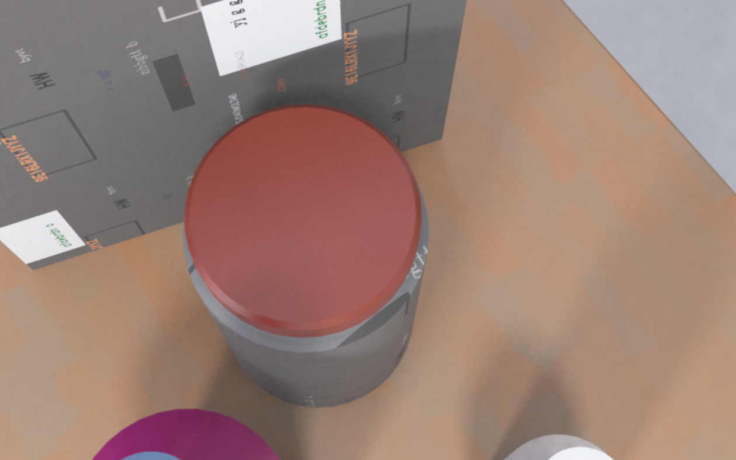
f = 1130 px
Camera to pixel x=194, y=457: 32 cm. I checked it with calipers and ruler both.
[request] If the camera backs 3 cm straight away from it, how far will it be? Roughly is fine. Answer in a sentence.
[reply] That comes to 35 cm.
